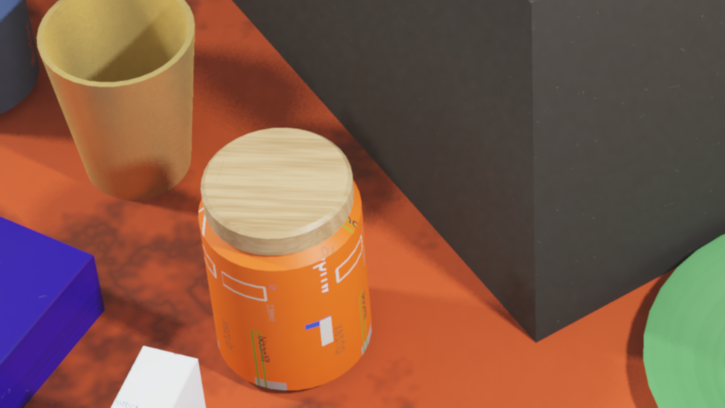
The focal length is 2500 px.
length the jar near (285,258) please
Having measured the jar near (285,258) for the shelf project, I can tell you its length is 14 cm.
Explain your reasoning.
Real size: about 14.0 cm (given)
So the length is 14.0 cm.
